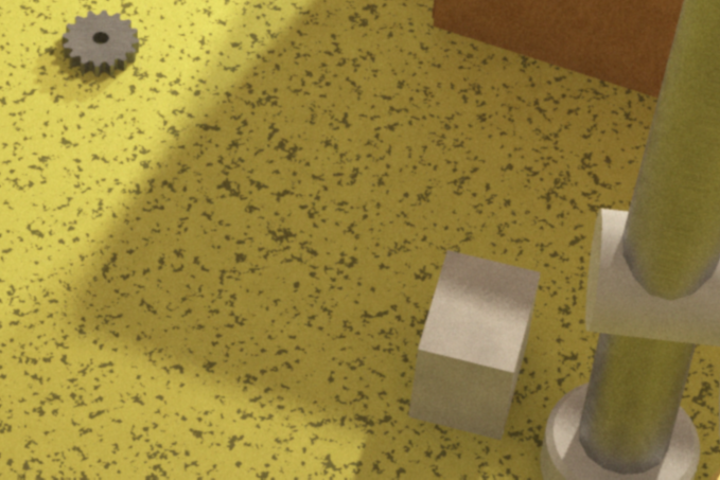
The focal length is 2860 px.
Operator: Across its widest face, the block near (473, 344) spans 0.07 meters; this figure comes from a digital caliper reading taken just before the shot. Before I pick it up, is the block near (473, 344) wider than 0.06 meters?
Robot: Yes.
